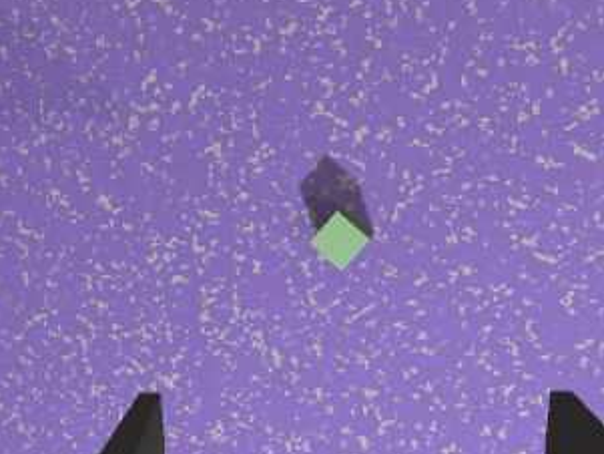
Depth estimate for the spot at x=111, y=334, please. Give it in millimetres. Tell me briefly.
Estimated at 468 millimetres.
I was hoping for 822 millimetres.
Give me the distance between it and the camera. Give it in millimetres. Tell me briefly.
About 468 millimetres.
